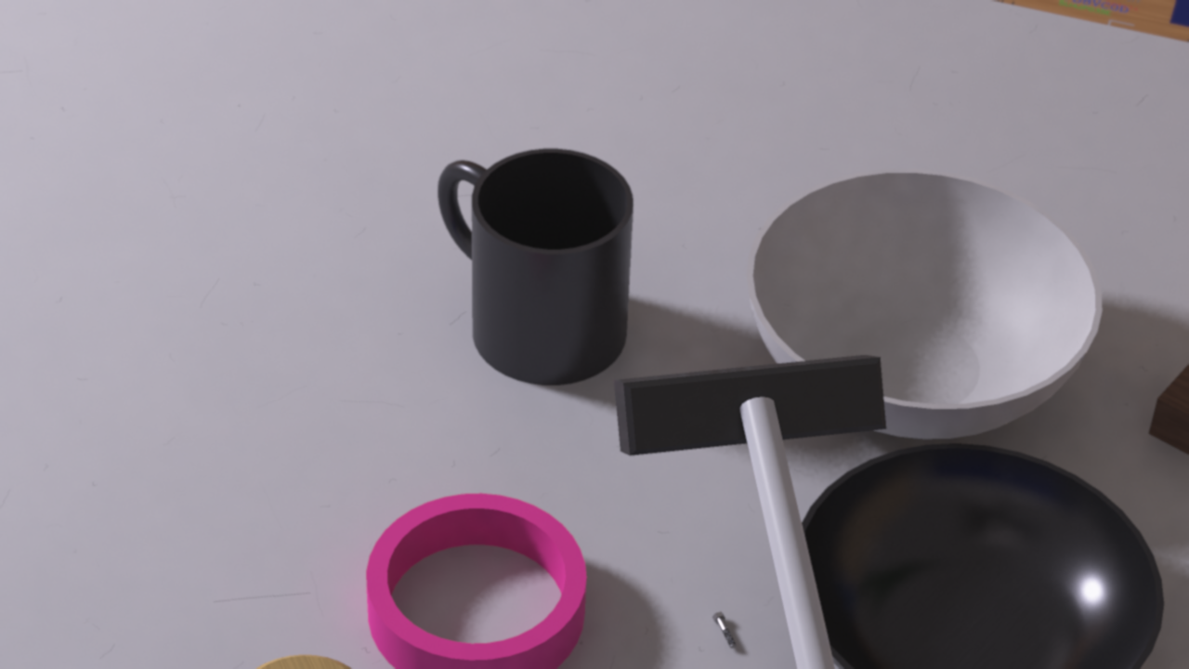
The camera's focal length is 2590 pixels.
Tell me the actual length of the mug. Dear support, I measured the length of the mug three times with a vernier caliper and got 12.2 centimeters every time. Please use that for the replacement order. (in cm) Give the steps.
Physical span = 12.2 cm (your figure)
So the length is 12.2 cm.
